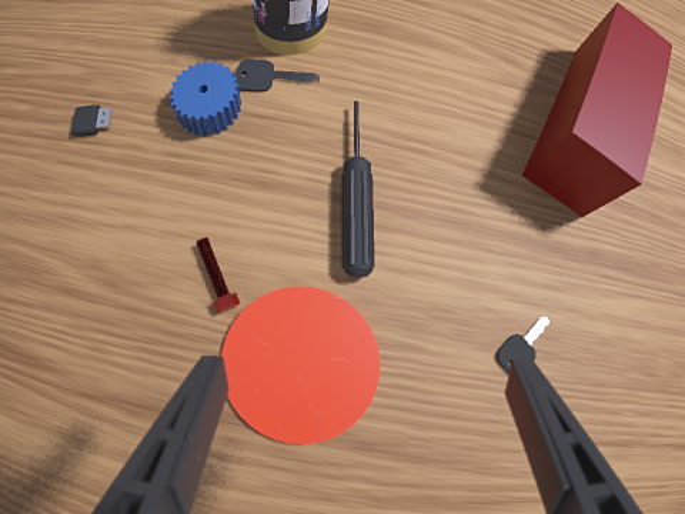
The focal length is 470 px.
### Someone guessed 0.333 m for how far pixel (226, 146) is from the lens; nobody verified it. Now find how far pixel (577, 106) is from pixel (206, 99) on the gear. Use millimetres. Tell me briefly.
Approximately 223 millimetres.

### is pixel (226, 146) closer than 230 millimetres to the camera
no

